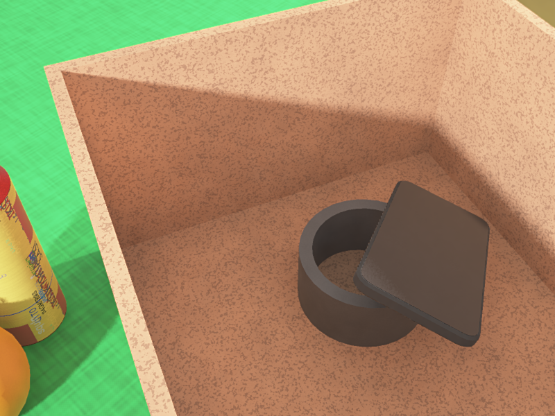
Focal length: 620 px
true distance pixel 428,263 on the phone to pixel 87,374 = 9 in.
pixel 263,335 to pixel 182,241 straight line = 4 in.
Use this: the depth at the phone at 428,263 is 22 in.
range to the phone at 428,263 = 22 in.
